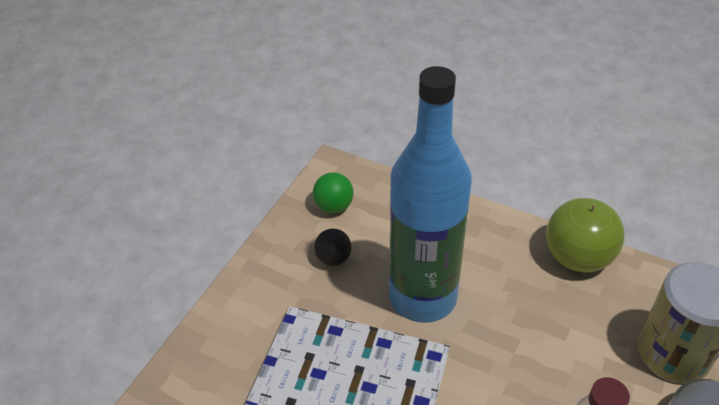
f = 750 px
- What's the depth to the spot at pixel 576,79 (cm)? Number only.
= 236.5
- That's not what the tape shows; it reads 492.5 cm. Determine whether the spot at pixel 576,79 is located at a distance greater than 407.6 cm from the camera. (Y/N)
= Y
